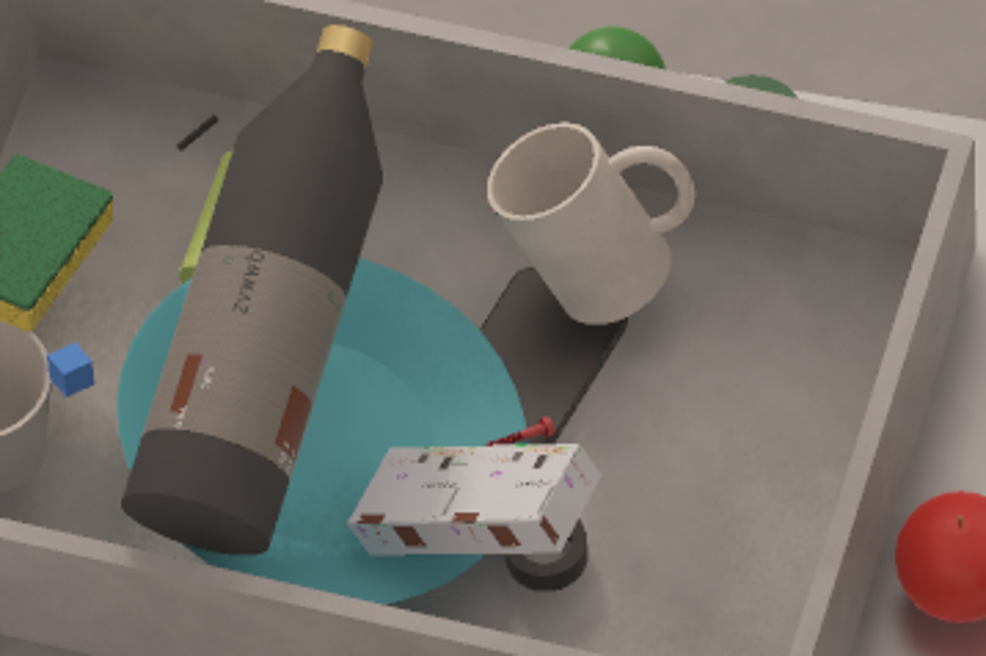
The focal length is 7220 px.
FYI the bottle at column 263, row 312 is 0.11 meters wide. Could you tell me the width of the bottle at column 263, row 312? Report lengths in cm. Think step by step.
Real size ~ 11.0 cm (your figure)
Answer: 11.0 cm
